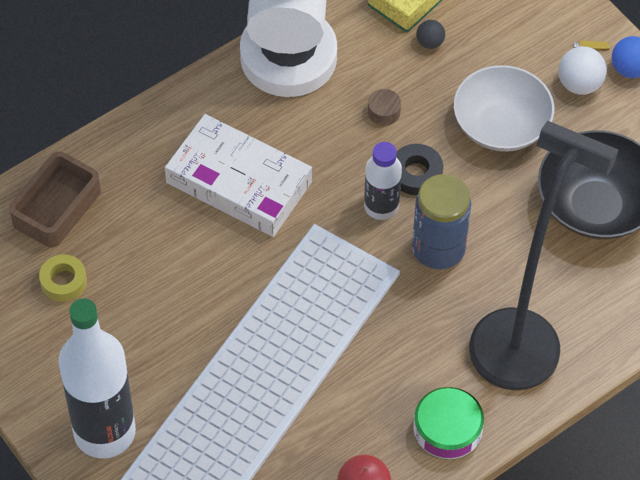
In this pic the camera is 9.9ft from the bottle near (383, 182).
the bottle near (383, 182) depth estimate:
9.9ft.
